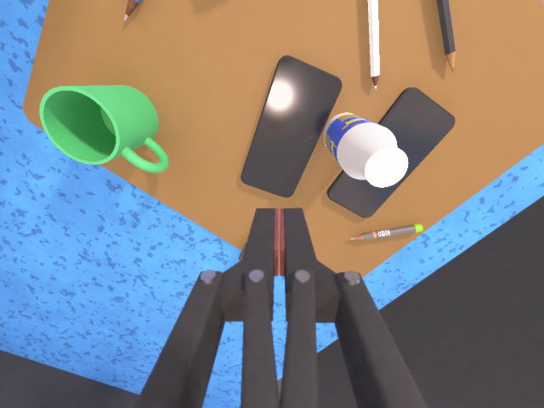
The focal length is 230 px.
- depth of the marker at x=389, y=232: 32.1 cm
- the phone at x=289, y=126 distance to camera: 25.9 cm
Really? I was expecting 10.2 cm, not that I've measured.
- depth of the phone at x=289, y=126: 25.9 cm
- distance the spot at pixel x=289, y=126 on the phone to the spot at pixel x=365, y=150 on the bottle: 10.9 cm
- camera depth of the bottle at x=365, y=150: 17.5 cm
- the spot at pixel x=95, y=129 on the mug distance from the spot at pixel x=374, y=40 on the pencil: 30.1 cm
